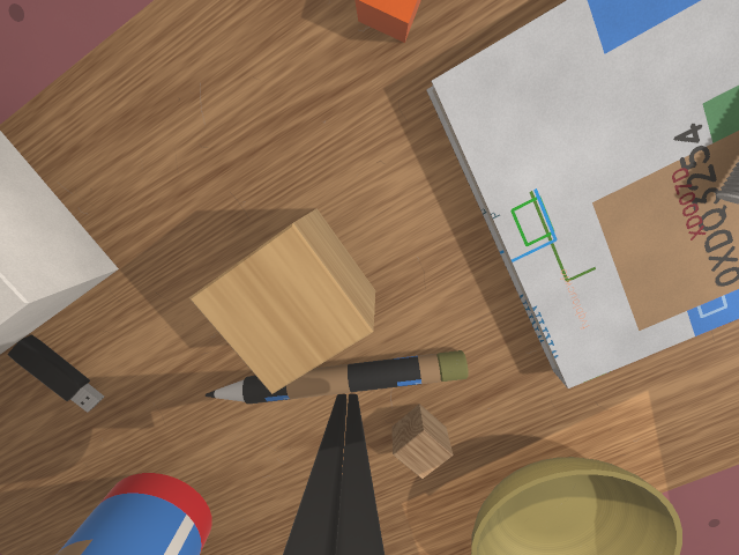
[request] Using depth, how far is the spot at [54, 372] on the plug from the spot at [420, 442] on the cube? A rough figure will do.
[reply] Just about 8in.
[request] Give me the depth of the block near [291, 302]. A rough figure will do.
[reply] That's 5in.
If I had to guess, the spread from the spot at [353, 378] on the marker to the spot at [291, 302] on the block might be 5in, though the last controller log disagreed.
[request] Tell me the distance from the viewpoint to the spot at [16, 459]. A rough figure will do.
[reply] About 9in from the camera.
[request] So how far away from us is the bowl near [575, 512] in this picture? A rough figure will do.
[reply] That's 9in.
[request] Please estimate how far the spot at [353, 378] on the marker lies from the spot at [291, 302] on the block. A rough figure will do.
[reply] roughly 3in
